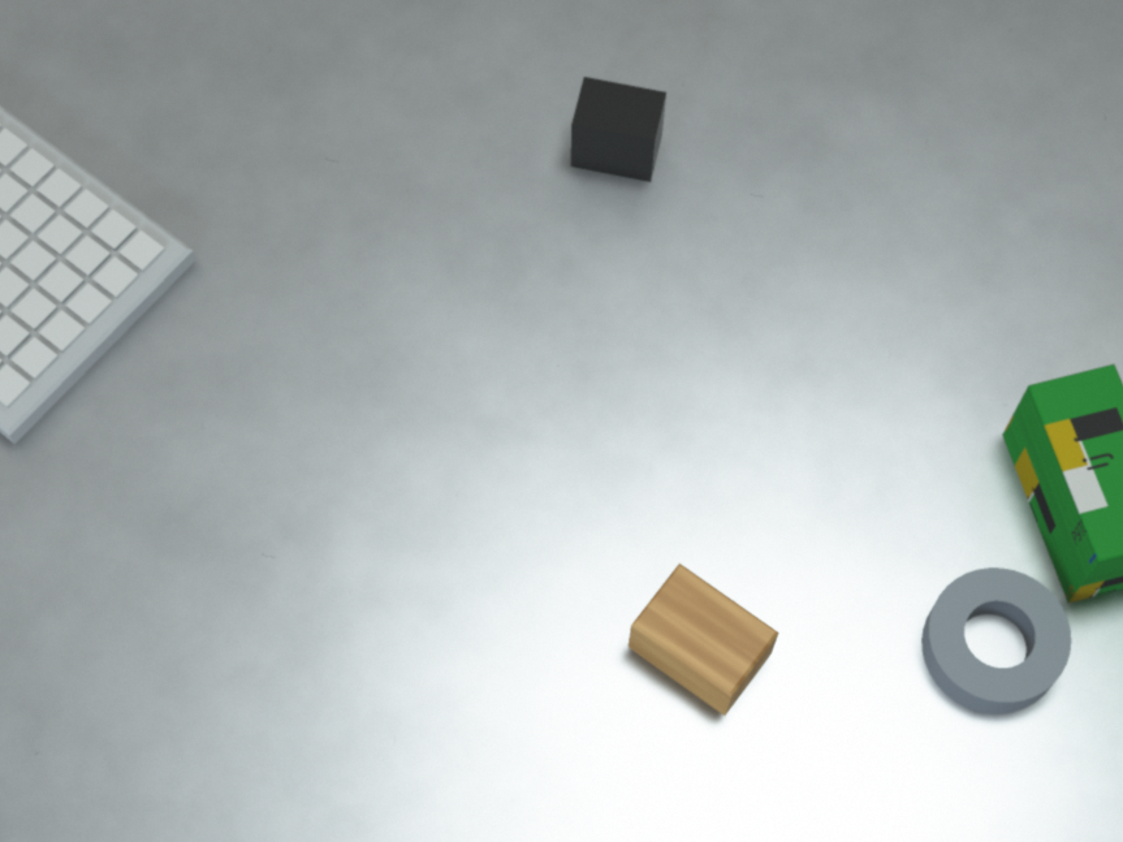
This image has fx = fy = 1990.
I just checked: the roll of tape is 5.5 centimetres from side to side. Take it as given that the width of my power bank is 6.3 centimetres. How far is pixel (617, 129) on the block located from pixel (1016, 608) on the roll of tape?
26 centimetres
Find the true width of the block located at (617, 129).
3.8 centimetres
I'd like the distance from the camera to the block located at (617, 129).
84.4 centimetres.
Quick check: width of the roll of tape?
5.5 centimetres wide.
